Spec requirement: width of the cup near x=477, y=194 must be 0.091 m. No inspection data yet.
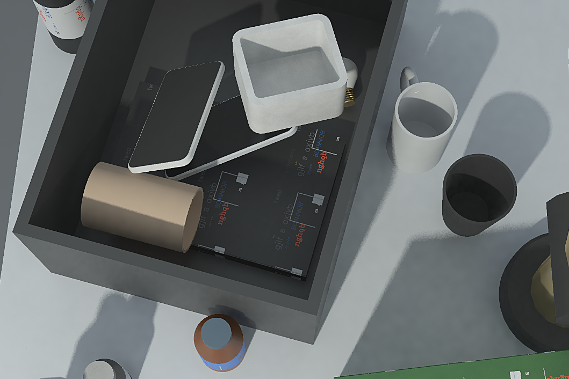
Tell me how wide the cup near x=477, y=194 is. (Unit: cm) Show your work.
Distance ≈ 114.1 cm
Endpoints: (442, 213), (509, 169)
Apparent size = √((509 − 442)² + (213 − 169)²) = 80 px
Focal length ≈ 1080 px
Real size = distance × apparent size ÷ focal length = 114.1 × 80 ÷ 1080 = 8.5 cm
